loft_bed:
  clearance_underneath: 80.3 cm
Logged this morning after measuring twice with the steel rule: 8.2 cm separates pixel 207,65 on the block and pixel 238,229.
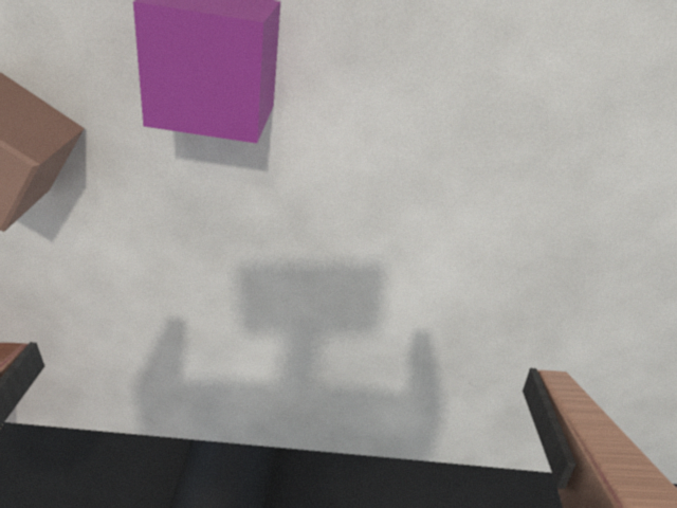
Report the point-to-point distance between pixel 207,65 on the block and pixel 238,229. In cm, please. 8.2 cm
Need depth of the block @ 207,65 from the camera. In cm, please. 13.9 cm
